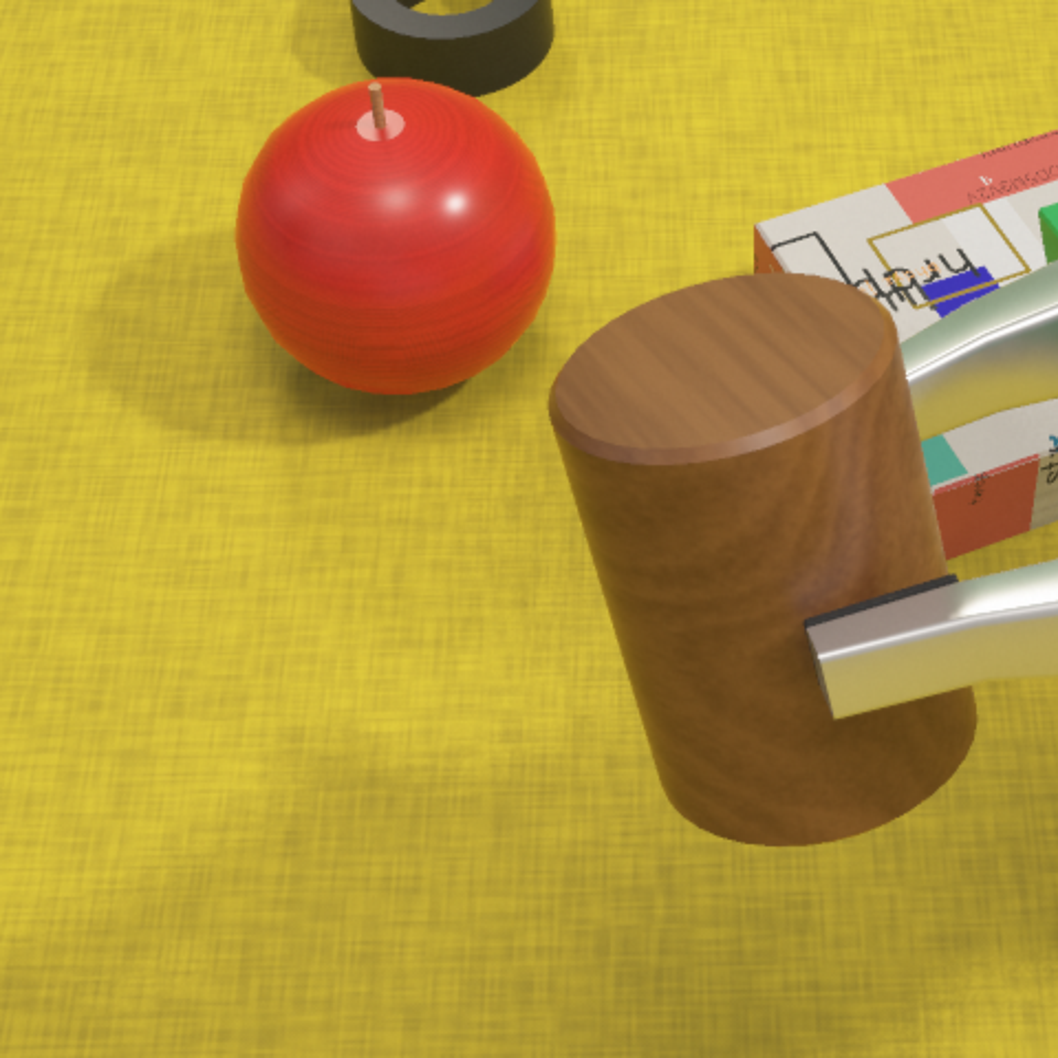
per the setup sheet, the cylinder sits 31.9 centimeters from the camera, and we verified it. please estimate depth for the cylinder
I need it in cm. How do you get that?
Depth = 31.9 cm (given)
There's nothing to calculate: the depth is 31.9 cm.
